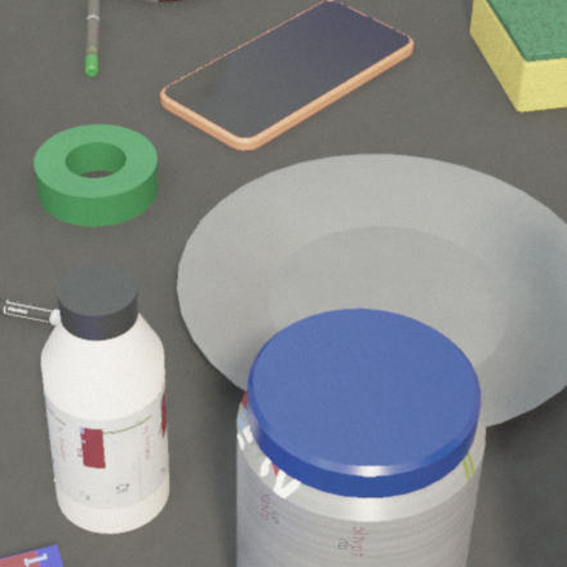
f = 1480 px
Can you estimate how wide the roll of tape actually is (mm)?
roughly 63 mm
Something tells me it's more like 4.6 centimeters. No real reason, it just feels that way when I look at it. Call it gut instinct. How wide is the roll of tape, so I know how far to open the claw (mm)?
roughly 63 mm
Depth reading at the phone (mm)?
roughly 867 mm
